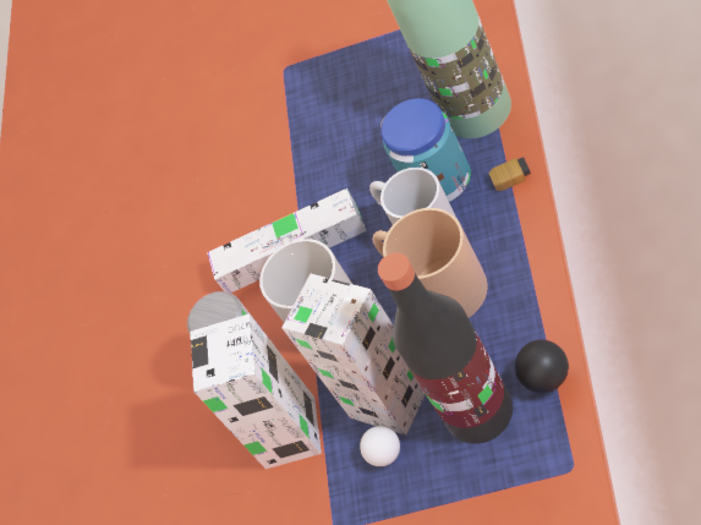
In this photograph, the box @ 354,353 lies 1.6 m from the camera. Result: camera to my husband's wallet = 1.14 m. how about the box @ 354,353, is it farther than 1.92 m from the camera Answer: no
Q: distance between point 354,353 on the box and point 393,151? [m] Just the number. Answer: 0.36
